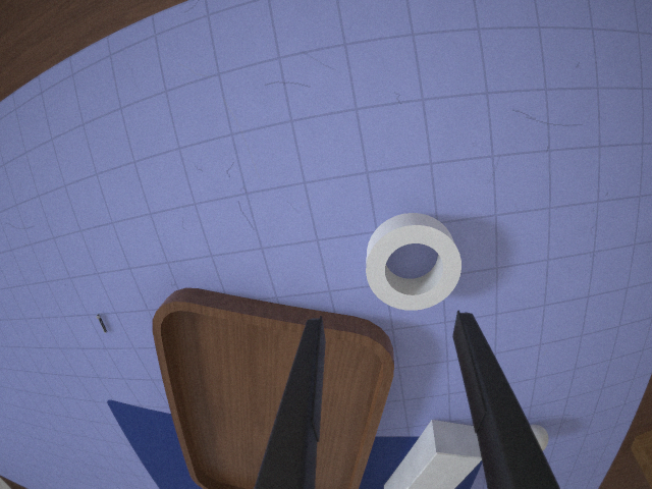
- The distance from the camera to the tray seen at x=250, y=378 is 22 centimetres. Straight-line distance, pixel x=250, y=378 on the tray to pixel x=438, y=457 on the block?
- 12.5 centimetres
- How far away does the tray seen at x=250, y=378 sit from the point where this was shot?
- 22 centimetres
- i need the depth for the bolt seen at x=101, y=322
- 22 centimetres
